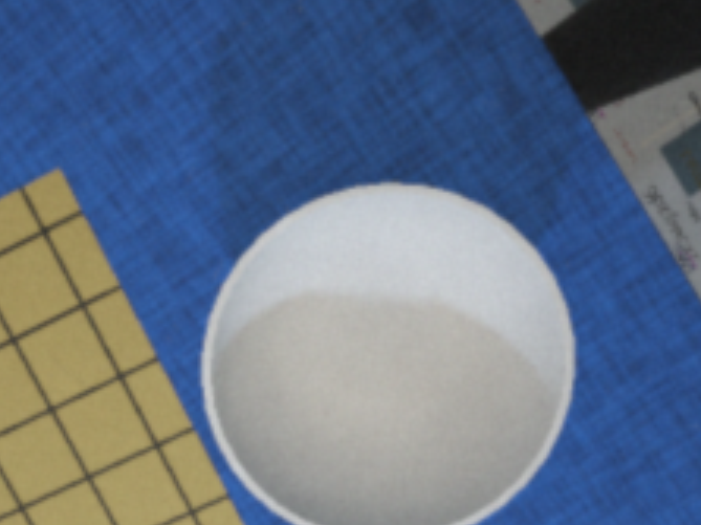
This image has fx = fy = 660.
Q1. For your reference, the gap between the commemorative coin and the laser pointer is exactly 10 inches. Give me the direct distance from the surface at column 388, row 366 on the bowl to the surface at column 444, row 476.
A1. 2 inches

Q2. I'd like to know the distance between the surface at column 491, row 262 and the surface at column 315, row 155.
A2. 3.3 inches

